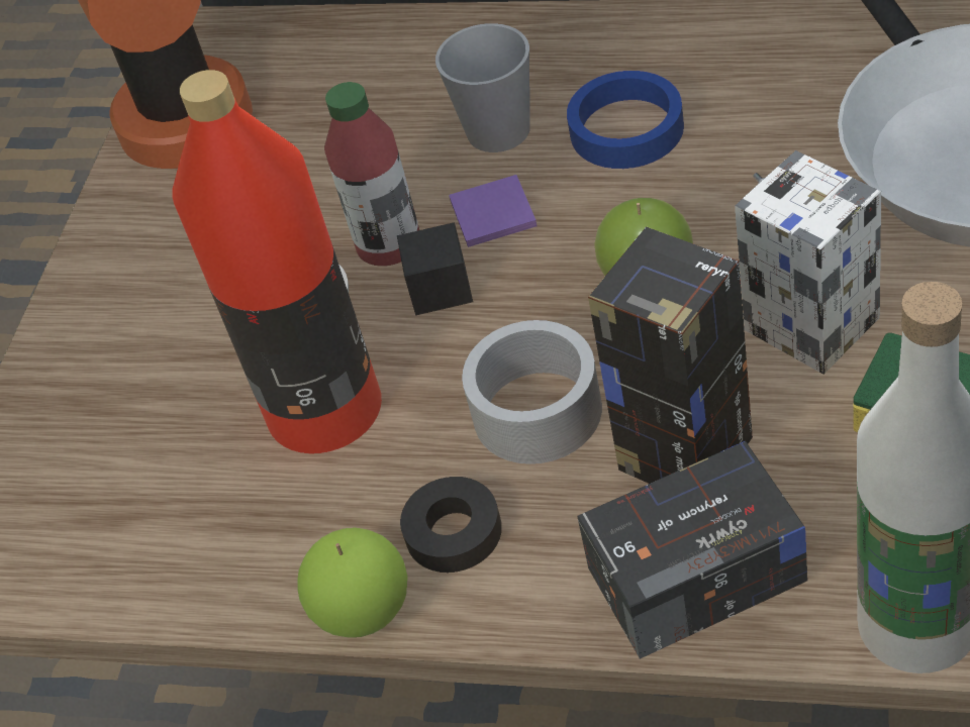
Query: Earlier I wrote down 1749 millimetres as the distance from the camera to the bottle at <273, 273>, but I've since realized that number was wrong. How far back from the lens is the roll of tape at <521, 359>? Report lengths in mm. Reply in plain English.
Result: 1257 millimetres.
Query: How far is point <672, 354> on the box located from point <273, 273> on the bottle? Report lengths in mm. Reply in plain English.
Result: Estimated: 267 millimetres.
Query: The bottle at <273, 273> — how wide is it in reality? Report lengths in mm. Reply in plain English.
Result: Something like 85 millimetres.
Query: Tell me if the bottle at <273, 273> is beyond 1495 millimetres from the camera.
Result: no
